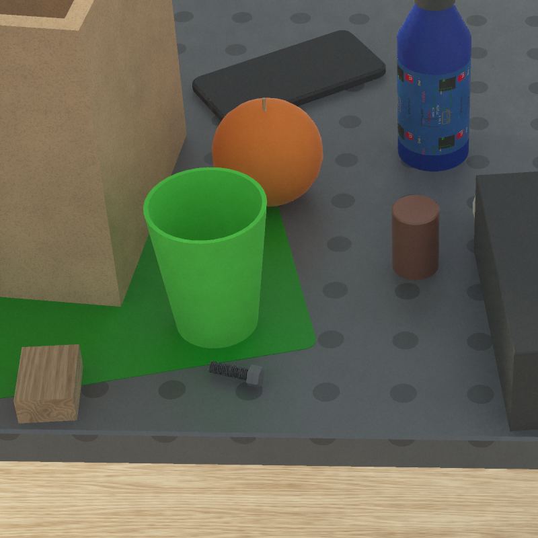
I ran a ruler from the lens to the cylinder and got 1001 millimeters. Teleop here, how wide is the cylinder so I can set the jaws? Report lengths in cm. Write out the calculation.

Distance = 100.1 cm, as given
Edge pixels: (392, 237), (438, 237)
Span in the image = 438 - 392 = 46 px
Focal length ~ 1680 px
Real span = distance * span in the image / focal length = 100.1 * 46 / 1680 = 2.7 cm
